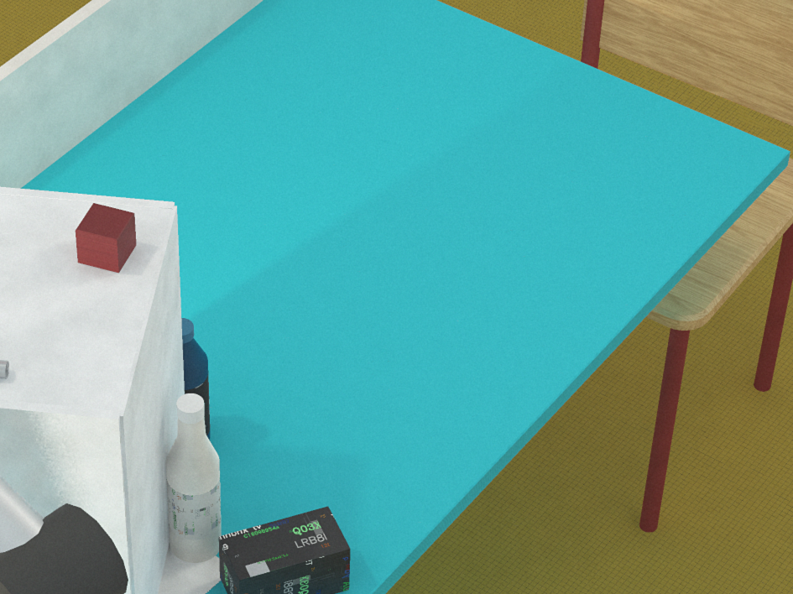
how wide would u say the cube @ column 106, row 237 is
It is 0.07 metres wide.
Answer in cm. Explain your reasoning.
Physical span ≈ 7.0 cm (your figure)
There's nothing to calculate: the width is 7.0 cm.
